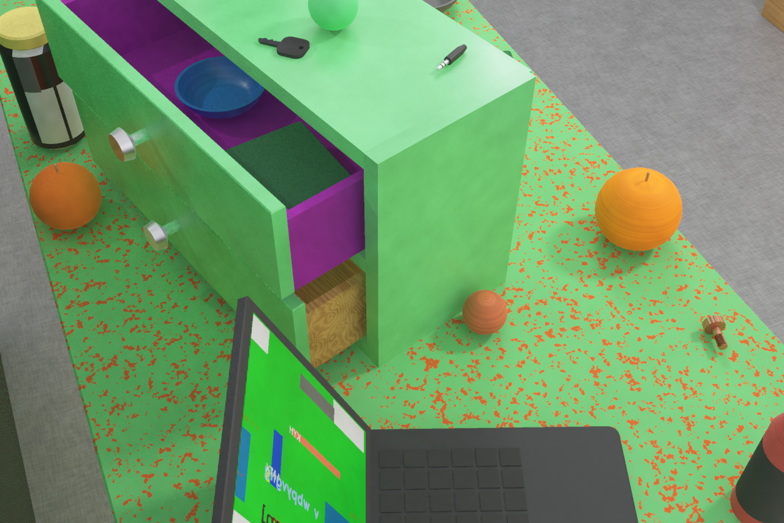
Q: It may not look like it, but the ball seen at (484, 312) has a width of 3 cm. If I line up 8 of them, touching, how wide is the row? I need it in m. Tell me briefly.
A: It works out to 0.24 meters.
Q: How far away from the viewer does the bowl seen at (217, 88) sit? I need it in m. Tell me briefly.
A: Depth: 0.664 meters.
